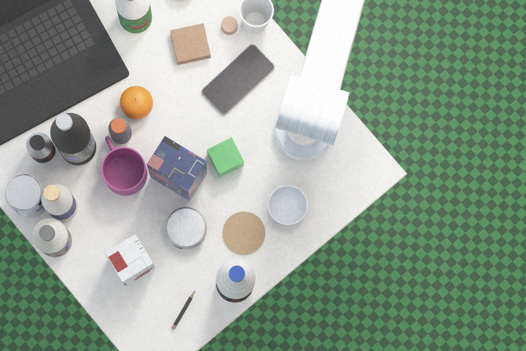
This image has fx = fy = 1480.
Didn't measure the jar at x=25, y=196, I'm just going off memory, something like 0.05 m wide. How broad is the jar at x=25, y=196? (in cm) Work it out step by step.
Distance ≈ 294.7 cm
Edge pixels: (5, 196), (41, 196)
Size in pixels = 41 - 5 = 36 px
Actual size = distance * size in pixels / focal length = 294.7 * 36 / 1480 = 7.2 cm
